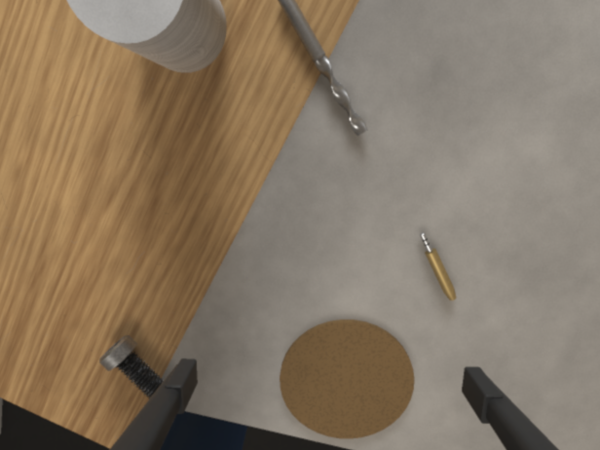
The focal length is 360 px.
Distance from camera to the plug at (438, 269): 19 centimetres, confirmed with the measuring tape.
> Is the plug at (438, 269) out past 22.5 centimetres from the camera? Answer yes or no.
no
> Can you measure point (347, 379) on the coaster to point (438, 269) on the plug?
about 8.4 centimetres
